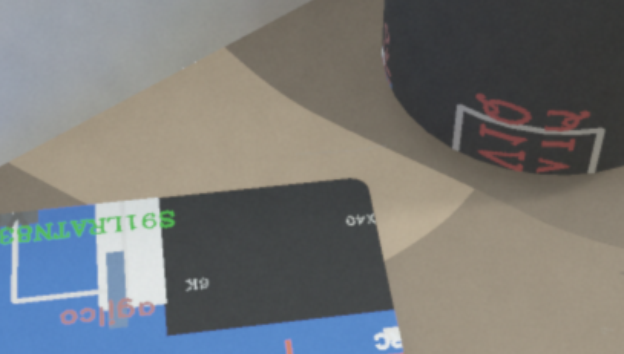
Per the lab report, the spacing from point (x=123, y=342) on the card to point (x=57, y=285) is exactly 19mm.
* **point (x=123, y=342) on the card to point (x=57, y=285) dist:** 19mm
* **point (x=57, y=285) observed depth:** 249mm
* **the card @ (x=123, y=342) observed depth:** 240mm
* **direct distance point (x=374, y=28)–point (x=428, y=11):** 53mm
